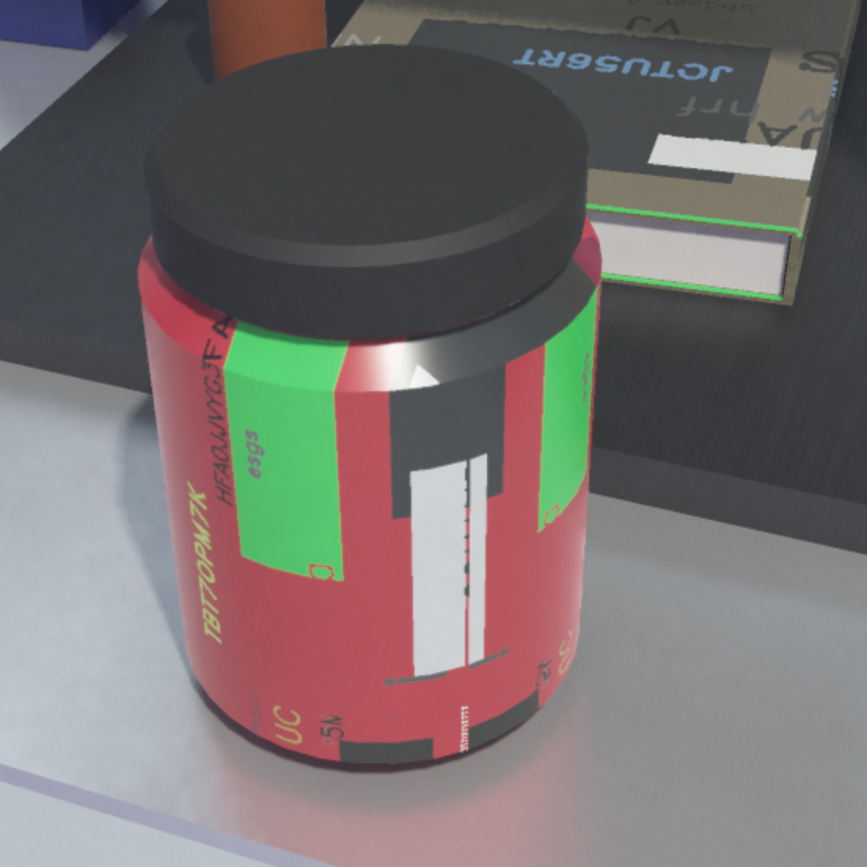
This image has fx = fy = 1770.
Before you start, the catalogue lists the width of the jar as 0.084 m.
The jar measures 0.084 m across.
